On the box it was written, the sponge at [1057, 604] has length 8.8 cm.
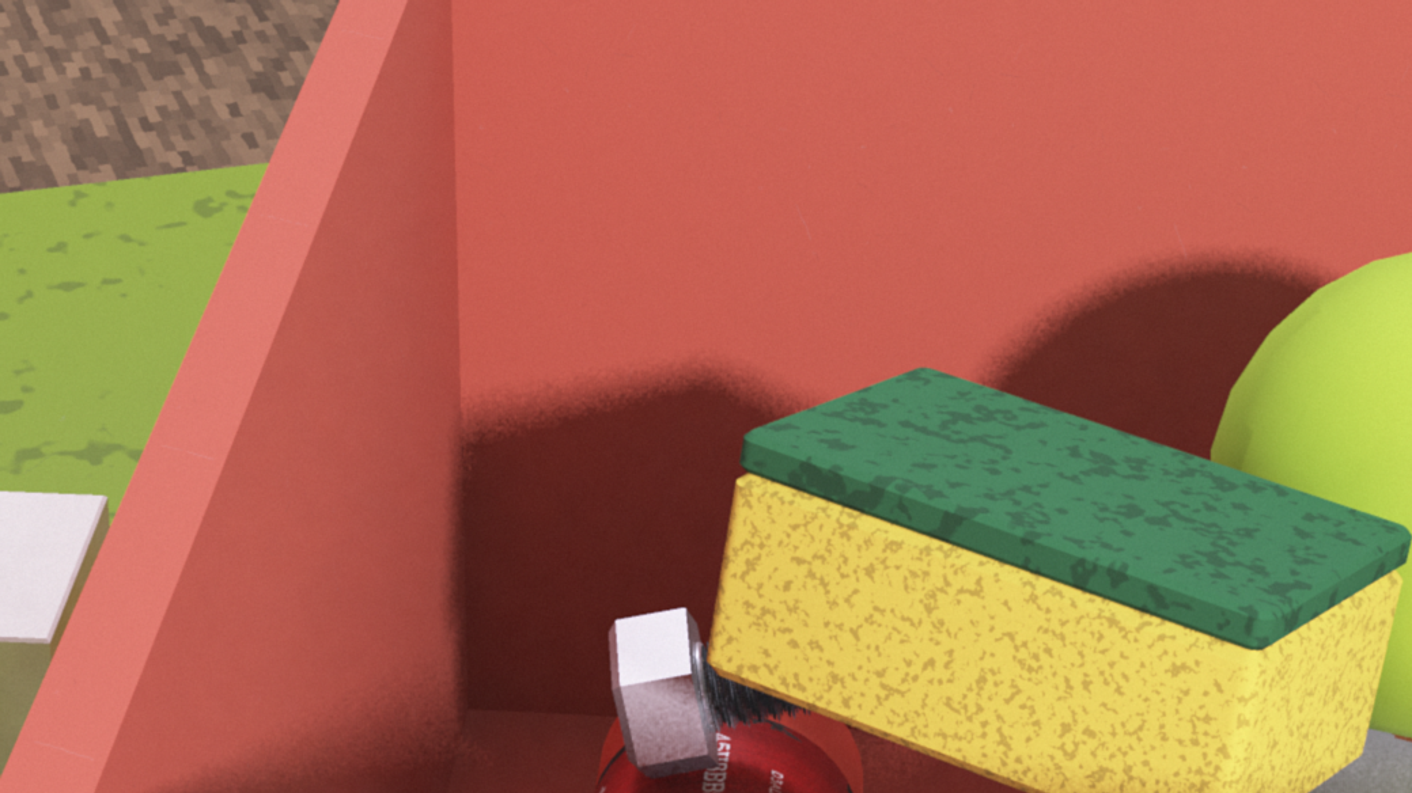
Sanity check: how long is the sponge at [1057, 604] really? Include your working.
Physical size ~ 8.8 cm (your figure)
So the length is 8.8 cm.
